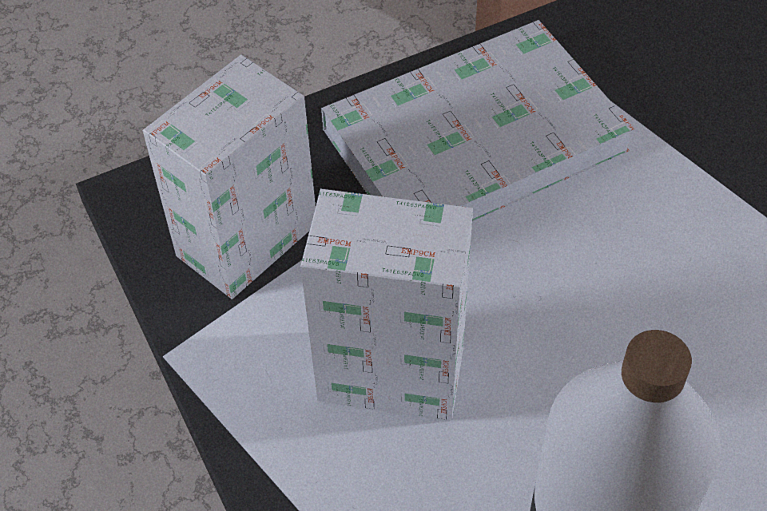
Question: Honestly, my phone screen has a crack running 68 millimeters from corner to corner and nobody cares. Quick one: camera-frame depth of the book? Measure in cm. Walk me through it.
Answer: True size ≈ 22.1 cm
Opposite edges: (357, 180), (594, 84)
Apparent size = √((594 − 357)² + (180 − 84)²) = 256 px
Focal length ≈ 1220 px
Distance = focal length × true size / apparent size = 1220 × 22.1 / 256 = 105.3 cm
